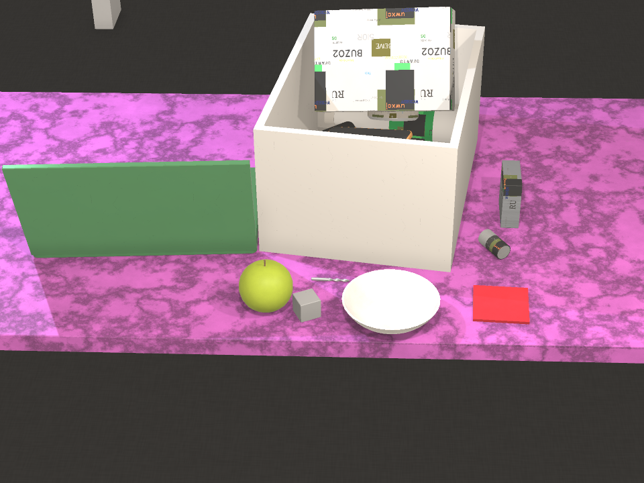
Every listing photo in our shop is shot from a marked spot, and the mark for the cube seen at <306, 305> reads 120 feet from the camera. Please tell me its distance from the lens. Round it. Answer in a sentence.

120 feet can't be right. It looks like about 6 feet.

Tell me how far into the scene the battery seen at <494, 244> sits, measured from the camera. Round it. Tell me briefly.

Around 6 feet.

